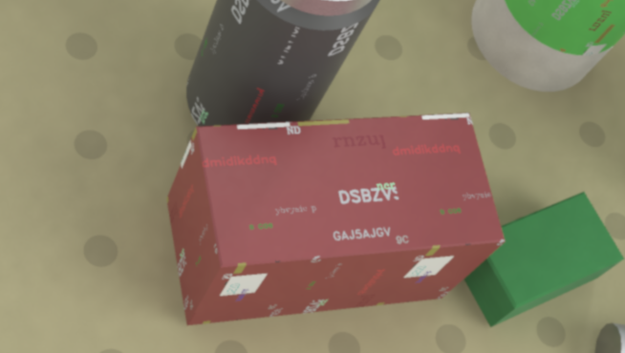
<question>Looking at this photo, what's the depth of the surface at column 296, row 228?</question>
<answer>around 49.2 cm</answer>
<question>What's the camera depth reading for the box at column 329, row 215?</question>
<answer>around 49.9 cm</answer>
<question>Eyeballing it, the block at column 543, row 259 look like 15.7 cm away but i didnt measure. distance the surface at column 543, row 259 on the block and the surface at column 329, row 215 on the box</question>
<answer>around 13.2 cm</answer>
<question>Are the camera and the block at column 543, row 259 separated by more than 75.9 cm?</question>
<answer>no</answer>
